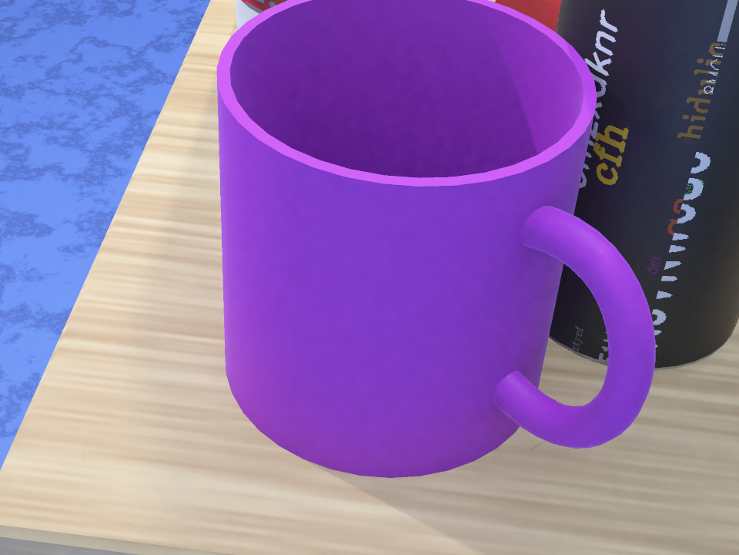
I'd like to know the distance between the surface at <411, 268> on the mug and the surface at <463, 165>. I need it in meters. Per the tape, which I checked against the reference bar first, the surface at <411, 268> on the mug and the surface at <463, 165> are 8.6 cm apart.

0.086

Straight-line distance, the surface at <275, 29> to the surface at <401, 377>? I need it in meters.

0.092

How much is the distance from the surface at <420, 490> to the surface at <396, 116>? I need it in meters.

0.103

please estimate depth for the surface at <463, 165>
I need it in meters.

0.345

